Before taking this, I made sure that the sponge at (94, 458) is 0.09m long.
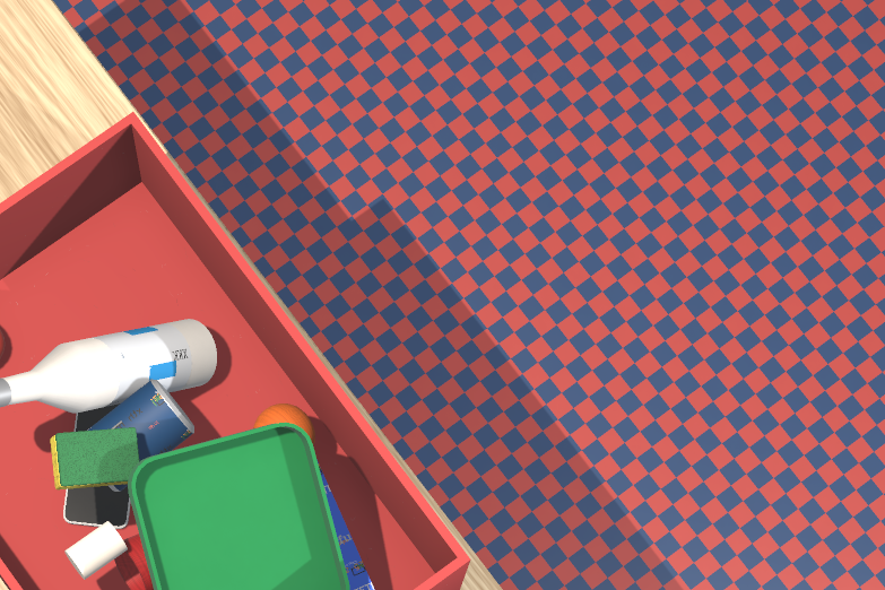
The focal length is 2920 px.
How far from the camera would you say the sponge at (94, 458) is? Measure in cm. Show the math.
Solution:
True size ~ 9.0 cm, as given
Opposite edges: (52, 461), (138, 454)
Apparent size = sqrt((138 - 52)**2 + (461 - 454)**2) = 86 px
Depth = focal length * true size / apparent size = 2920 * 9.0 / 86 = 305.6 cm
